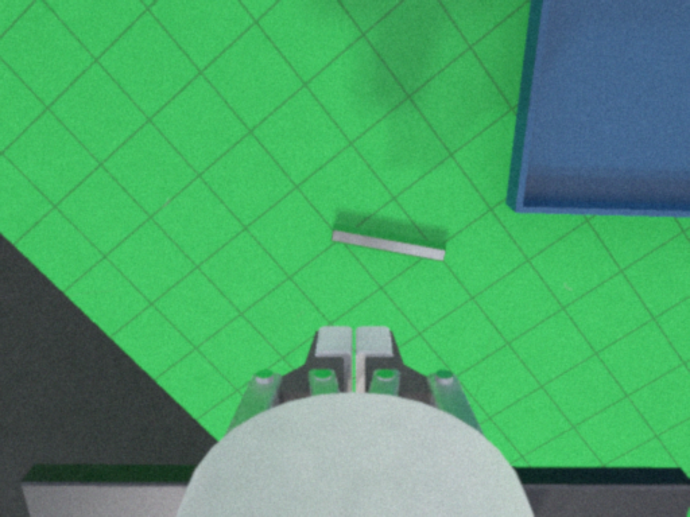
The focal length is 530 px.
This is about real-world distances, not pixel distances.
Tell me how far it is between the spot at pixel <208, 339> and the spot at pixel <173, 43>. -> Roughly 12.7 centimeters.
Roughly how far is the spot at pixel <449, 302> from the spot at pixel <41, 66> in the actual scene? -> Roughly 19.2 centimeters.
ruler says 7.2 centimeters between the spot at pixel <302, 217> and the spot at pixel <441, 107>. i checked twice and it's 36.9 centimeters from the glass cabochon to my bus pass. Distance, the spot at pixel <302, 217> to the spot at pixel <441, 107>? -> 7.2 centimeters.
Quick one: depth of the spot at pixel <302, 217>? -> Roughly 22.6 centimeters.
